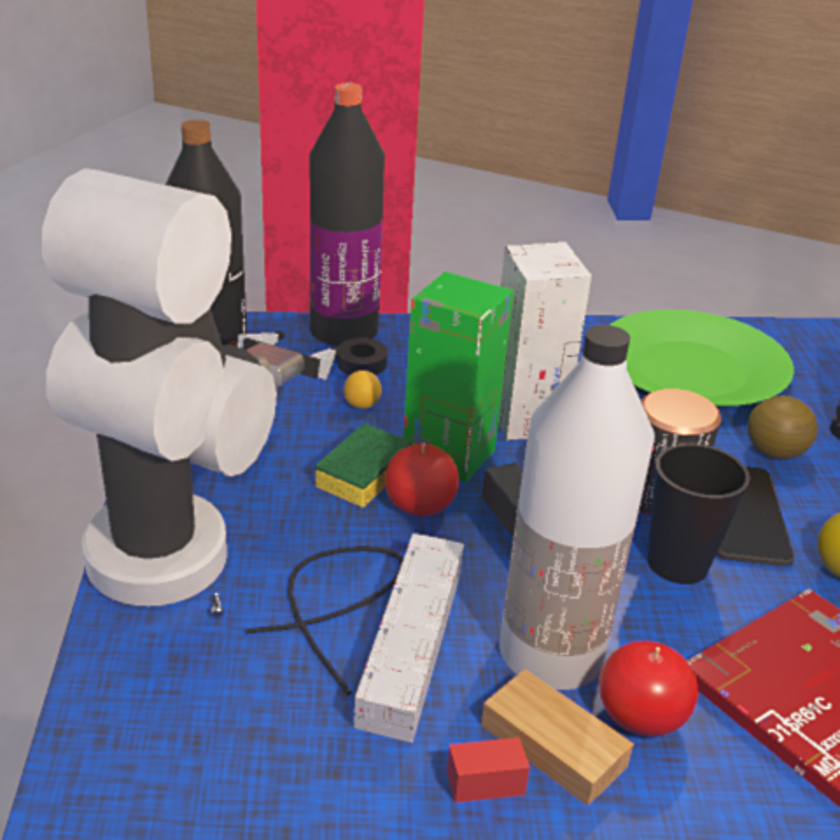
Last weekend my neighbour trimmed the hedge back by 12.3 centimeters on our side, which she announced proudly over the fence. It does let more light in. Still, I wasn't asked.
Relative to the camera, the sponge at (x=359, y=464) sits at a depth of 108.5 centimeters.
